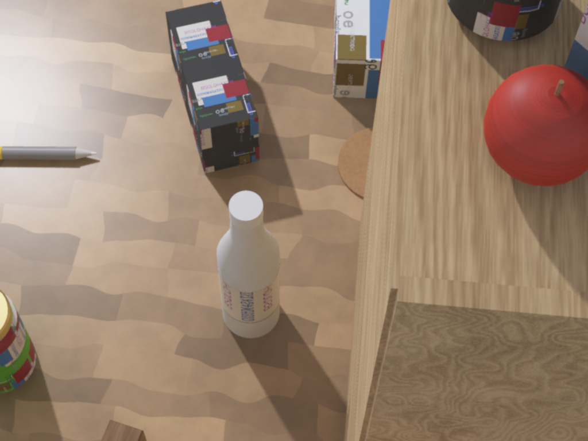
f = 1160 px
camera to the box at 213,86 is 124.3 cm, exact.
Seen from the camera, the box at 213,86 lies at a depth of 124.3 cm.
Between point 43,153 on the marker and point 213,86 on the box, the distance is 21 cm.
